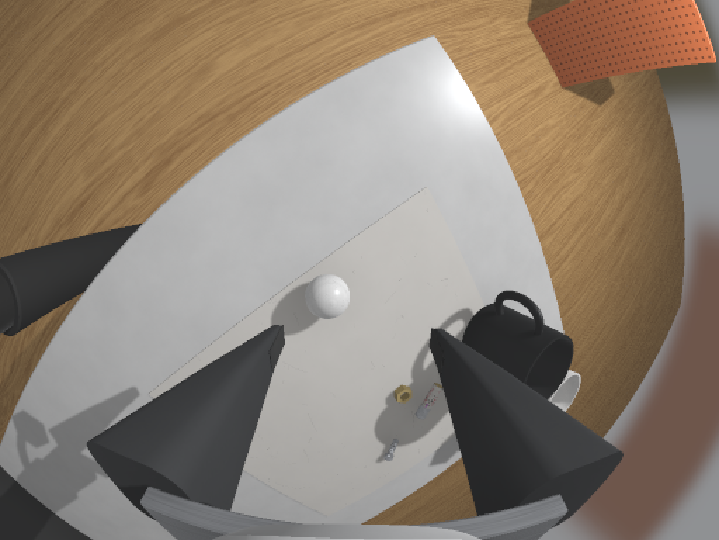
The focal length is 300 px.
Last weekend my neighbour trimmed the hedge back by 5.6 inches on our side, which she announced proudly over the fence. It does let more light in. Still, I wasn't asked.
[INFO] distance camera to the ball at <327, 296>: 9.4 inches
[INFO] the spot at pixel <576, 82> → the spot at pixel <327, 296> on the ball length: 73.1 inches
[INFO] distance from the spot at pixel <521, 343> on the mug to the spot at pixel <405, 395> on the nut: 6 inches
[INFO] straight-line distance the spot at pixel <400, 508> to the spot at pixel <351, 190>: 86.2 inches
